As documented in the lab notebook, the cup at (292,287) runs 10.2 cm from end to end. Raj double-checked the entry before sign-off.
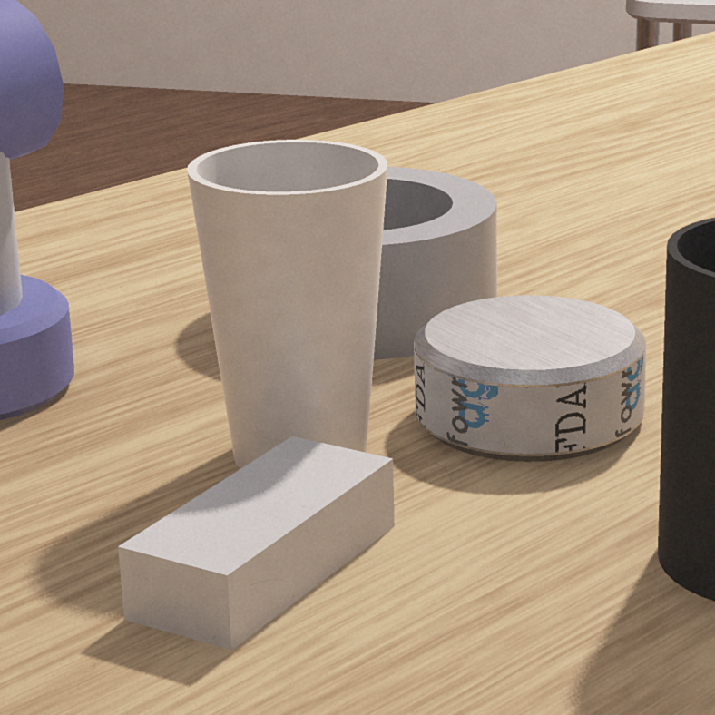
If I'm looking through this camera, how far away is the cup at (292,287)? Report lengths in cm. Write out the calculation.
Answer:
Real size ~ 10.2 cm, as given
Edges: (283, 140), (323, 442)
Size in the image = sqrt((323 - 283)**2 + (442 - 140)**2) = 305 px
Focal length ~ 1970 px
Depth = focal length * real size / size in the image = 1970 * 10.2 / 305 = 65.9 cm
